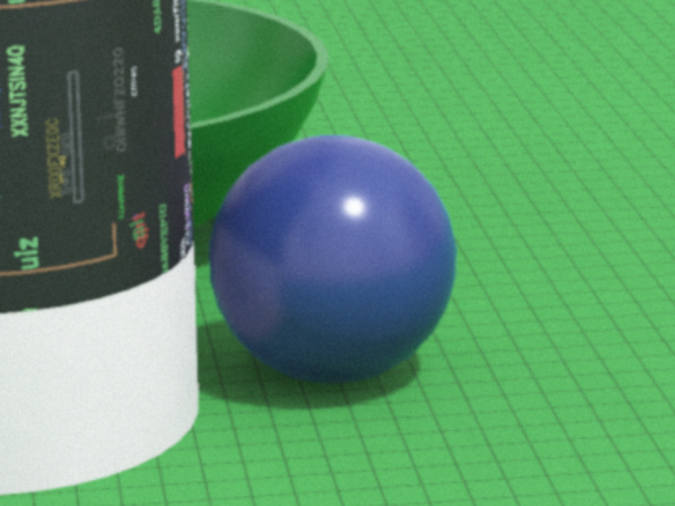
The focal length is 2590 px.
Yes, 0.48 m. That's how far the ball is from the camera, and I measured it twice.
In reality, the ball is 0.047 m wide.
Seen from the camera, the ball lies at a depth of 0.48 m.
